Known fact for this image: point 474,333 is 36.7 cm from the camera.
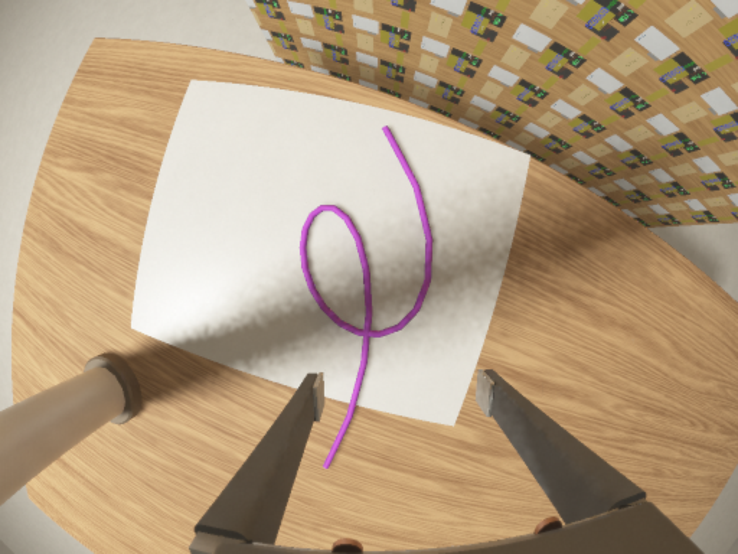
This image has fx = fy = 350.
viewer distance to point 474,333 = 36.7 cm
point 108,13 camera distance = 122.5 cm
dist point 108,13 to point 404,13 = 200.6 cm
